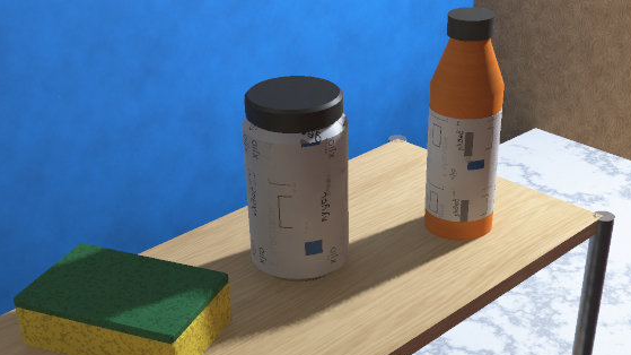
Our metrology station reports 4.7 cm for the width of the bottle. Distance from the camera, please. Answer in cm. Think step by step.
Real span ~ 4.7 cm, as given
Opposite edges: (429, 121), (500, 126)
Span in the image = sqrt((500 - 429)**2 + (126 - 121)**2) = 71 px
Focal length ~ 920 px
Depth = focal length * real span / span in the image = 920 * 4.7 / 71 = 60.9 cm
